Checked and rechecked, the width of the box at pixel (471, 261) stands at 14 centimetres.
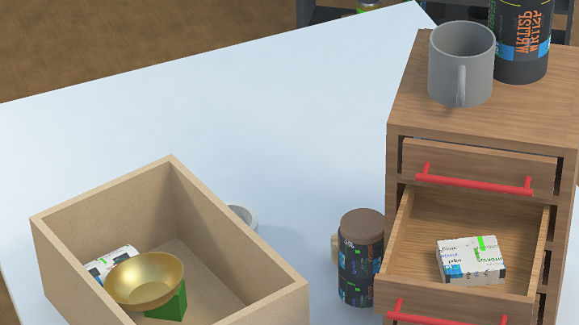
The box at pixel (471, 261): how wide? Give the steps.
Real size ~ 14.0 cm (from the question)
There's nothing to calculate: the width is 14.0 cm.
